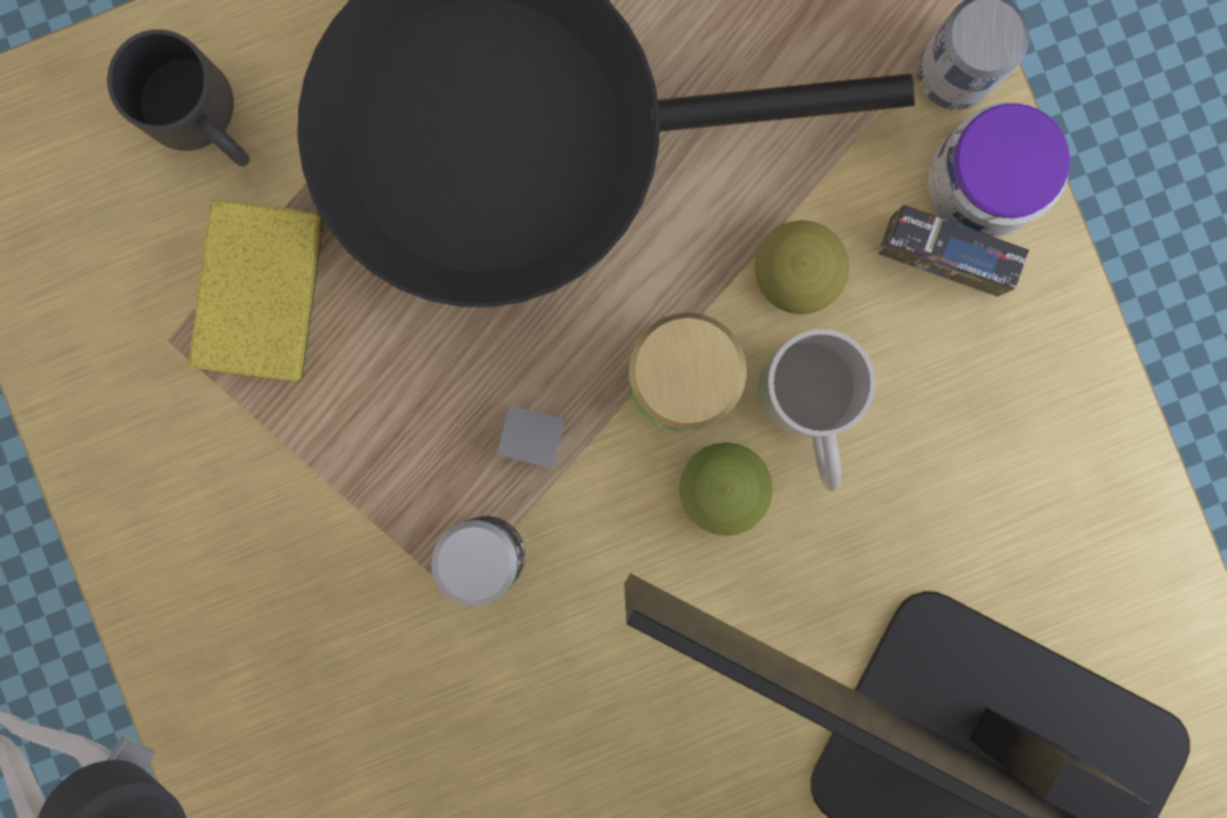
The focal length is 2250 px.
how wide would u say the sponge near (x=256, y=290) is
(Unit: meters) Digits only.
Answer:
0.08
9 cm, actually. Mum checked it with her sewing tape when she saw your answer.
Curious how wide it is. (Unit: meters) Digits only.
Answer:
0.09
